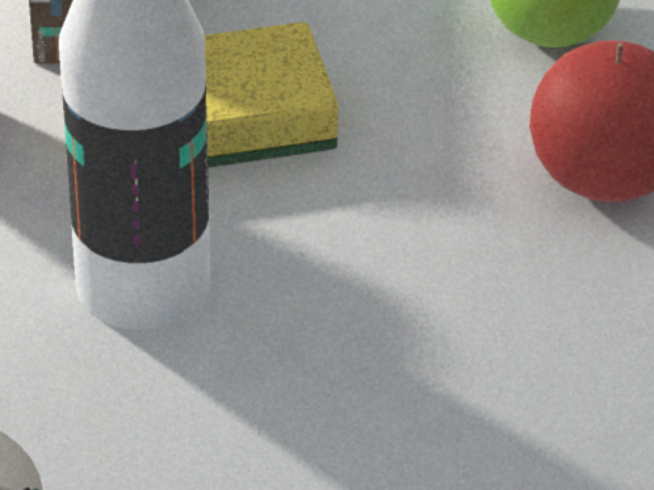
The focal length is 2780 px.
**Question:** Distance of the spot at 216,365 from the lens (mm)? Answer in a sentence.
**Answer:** Measured from the camera, the spot at 216,365 is 1201 millimeters away.

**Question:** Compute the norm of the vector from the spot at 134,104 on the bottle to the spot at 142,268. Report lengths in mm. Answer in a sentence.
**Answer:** Measured in 3D, the distance from the spot at 134,104 on the bottle to the spot at 142,268 is 92 millimeters.

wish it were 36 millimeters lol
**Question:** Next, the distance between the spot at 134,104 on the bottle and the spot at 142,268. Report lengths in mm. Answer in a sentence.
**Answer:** Measured in 3D, the distance from the spot at 134,104 on the bottle to the spot at 142,268 is 92 millimeters.

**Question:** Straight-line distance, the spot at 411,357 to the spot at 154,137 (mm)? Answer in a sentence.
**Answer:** The Euclidean distance from the spot at 411,357 to the spot at 154,137 measures 156 millimeters.

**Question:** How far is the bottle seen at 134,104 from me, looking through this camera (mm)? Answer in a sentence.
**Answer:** The scene depth at the bottle seen at 134,104 is 1129 millimeters.

